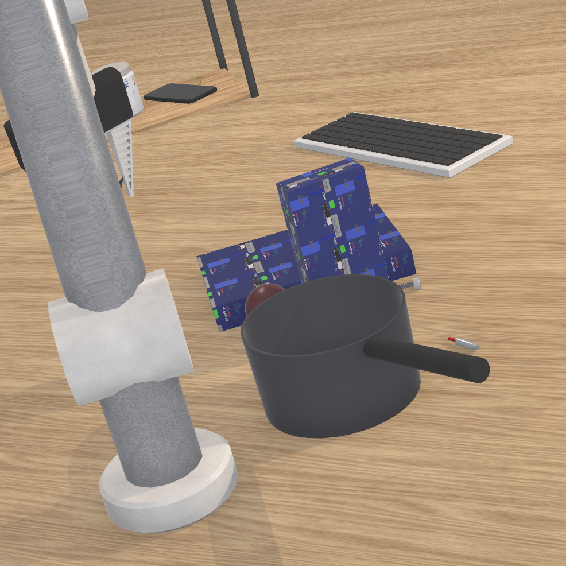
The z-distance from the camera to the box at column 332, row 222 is 1.379 m.
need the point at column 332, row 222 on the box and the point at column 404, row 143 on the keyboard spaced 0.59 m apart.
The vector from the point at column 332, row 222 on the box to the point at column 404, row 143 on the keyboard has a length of 0.568 m.
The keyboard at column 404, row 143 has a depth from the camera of 1.913 m.
